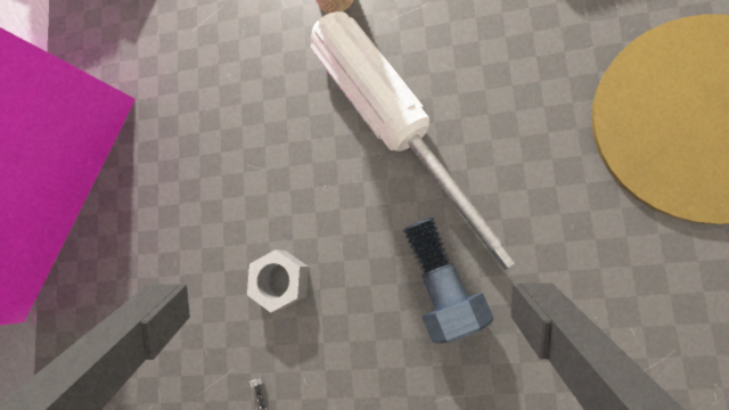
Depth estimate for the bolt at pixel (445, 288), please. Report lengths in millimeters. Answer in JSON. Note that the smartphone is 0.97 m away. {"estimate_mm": 185}
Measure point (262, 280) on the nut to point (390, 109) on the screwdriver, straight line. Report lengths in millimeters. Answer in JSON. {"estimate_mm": 104}
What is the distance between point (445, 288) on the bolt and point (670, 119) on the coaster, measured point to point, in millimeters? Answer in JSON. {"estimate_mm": 125}
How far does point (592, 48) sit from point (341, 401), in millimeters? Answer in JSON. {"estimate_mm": 207}
